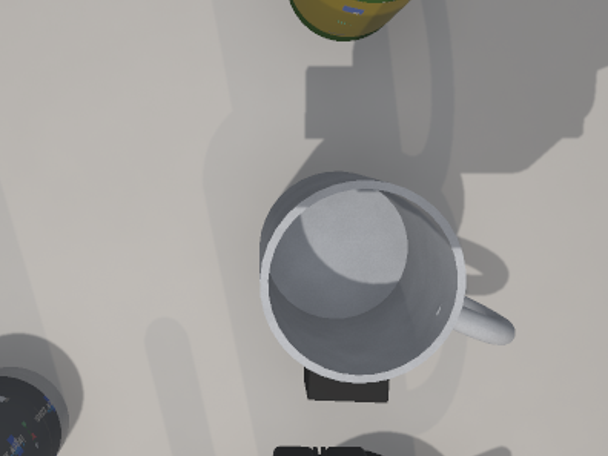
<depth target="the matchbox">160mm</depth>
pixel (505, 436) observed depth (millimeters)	365
